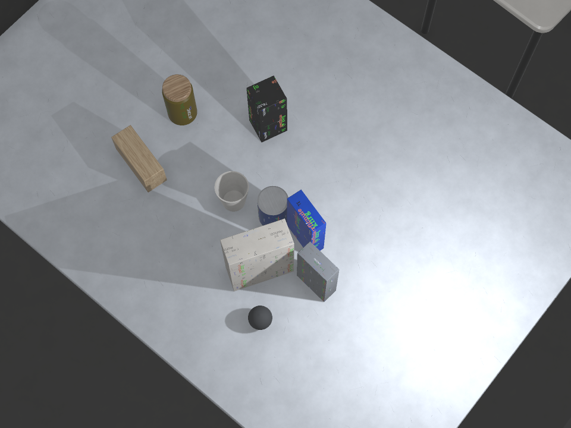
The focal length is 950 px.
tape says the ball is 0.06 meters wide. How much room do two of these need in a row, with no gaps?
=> 0.12 meters
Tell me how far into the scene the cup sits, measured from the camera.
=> 2.56 meters
